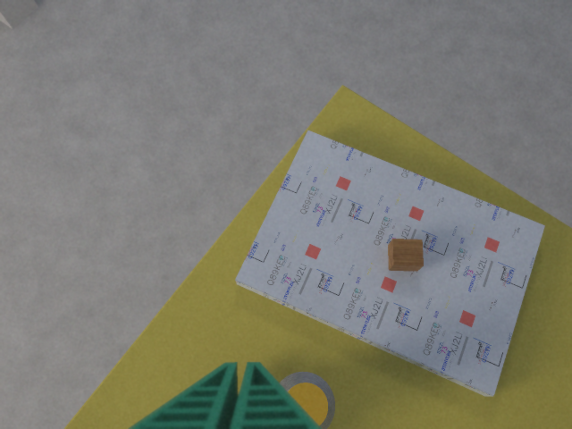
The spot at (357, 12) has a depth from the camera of 157.4 centimeters.
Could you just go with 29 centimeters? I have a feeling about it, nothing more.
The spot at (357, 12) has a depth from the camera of 157.4 centimeters.
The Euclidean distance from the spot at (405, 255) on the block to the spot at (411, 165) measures 11.8 centimeters.
